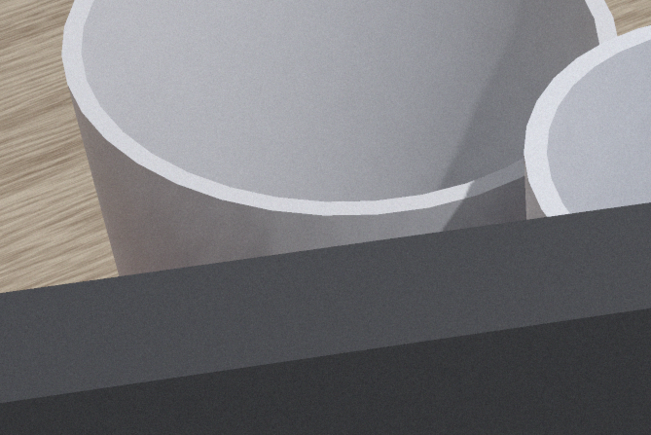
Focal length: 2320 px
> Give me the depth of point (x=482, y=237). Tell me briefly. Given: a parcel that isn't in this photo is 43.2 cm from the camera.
Somewhere near 20.1 cm.
